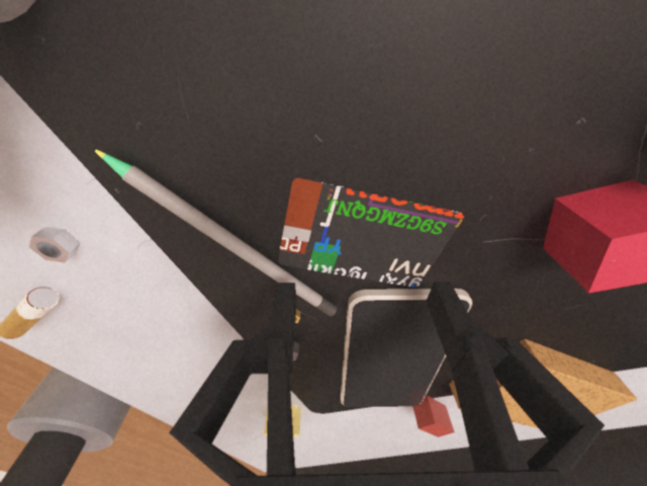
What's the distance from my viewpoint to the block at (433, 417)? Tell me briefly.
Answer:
Looks like 246 mm.
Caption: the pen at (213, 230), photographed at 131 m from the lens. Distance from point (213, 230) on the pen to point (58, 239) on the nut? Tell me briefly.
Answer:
Just about 80 mm.
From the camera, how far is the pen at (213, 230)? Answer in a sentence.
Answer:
It looks closer to 131 mm, so I'd double-check that 131 m.
